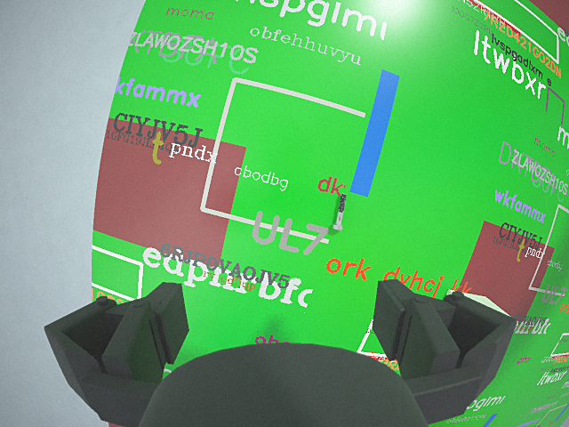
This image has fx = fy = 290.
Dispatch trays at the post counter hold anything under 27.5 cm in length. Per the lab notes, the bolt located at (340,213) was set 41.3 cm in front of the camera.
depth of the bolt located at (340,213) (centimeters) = 41.3
